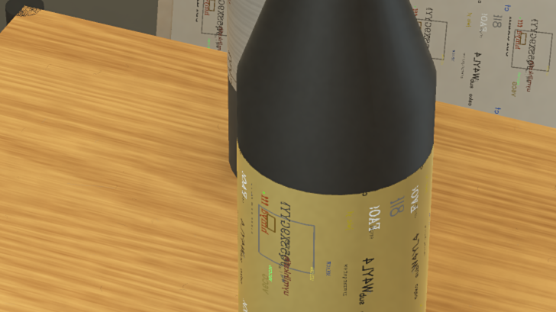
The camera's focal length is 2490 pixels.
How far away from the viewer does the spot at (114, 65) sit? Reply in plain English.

Approximately 992 mm.

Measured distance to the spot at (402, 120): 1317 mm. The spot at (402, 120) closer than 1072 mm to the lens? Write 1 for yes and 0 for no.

0

